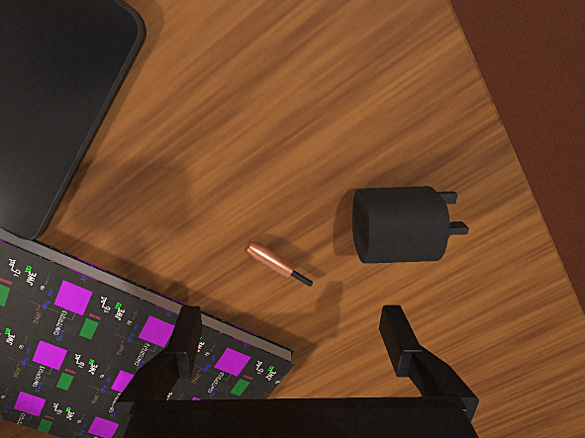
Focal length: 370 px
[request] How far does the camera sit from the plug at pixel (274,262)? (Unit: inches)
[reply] The plug at pixel (274,262) has a depth from the camera of 9 inches.
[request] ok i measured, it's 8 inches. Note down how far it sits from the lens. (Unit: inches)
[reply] The range from the camera to the plug at pixel (274,262) is 8 inches.
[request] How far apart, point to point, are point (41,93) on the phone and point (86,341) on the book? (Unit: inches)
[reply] Measured point to point, point (41,93) on the phone and point (86,341) on the book are 5.7 inches apart.
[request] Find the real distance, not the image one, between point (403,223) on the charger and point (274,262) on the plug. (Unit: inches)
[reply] Taking depth into account, point (403,223) on the charger and point (274,262) on the plug are 2.9 inches apart.
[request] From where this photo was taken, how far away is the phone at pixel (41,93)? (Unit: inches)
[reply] The camera is separated from the phone at pixel (41,93) by 6.5 inches.
